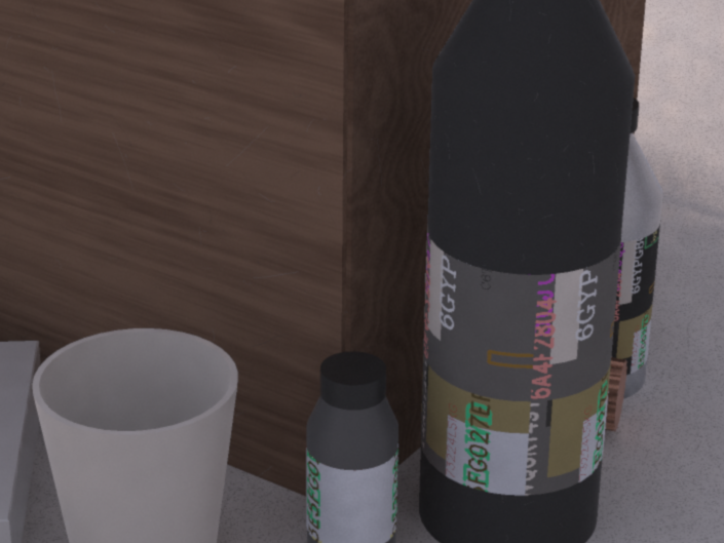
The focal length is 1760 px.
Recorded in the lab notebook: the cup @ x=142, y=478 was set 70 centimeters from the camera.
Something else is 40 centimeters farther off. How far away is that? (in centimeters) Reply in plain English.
That would be 110 centimeters.
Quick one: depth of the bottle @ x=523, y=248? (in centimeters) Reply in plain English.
That's 70 centimeters.
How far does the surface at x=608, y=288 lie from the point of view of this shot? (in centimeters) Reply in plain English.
The depth is 72.9 centimeters.
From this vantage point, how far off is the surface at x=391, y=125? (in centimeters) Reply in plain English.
That's 74.6 centimeters.
